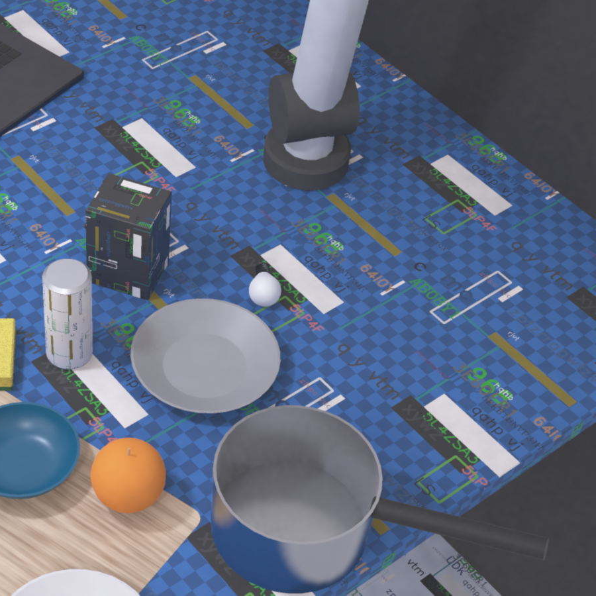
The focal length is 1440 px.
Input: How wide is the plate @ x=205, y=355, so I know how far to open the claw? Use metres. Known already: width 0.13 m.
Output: 0.13
